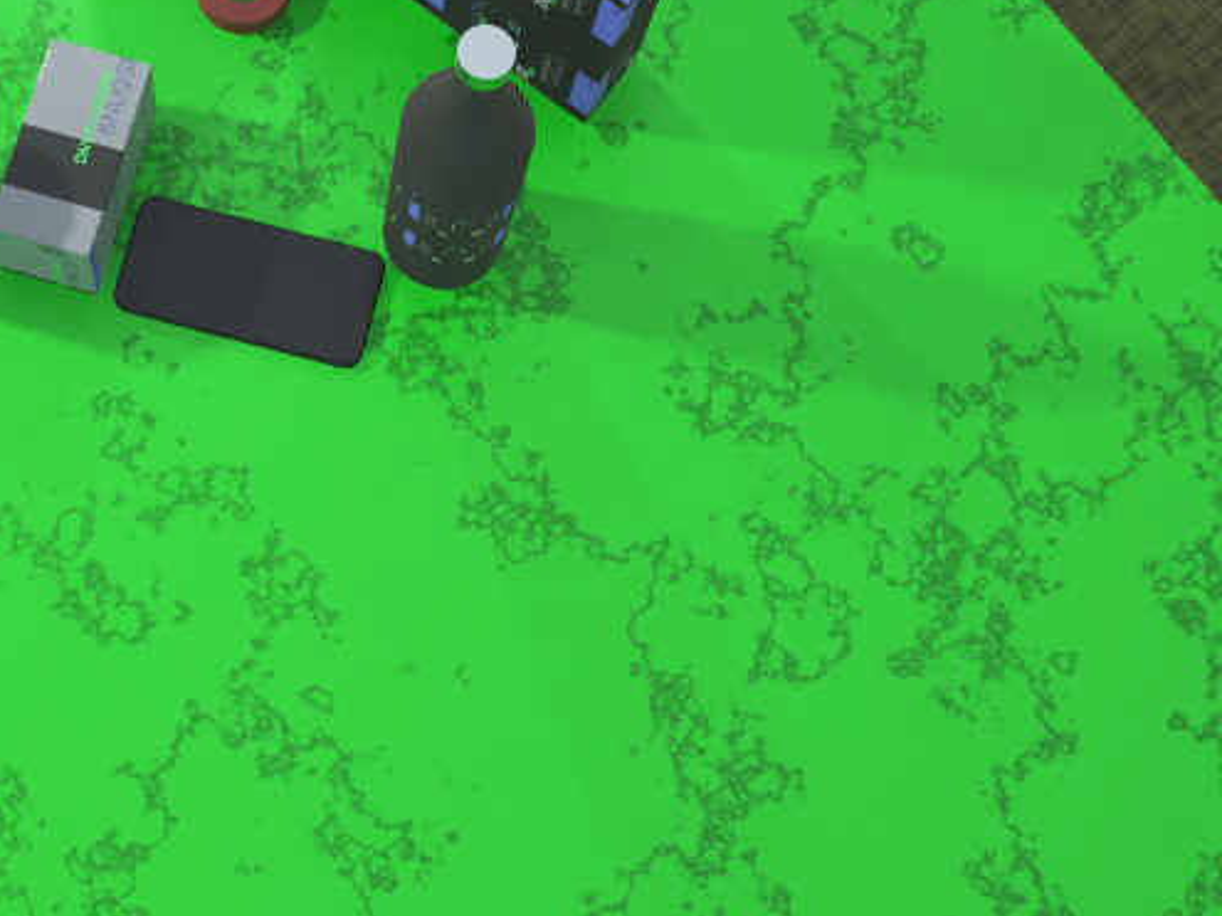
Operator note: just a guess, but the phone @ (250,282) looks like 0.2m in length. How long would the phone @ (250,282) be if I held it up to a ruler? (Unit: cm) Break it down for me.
Distance from the camera ≈ 156.3 cm
Endpoints: (127, 250), (371, 313)
Span in the image = √((371 − 127)² + (313 − 250)²) = 252 px
Focal length ≈ 2540 px
Actual span = distance from the camera × span in the image ÷ focal length = 156.3 × 252 ÷ 2540 = 15.5 cm
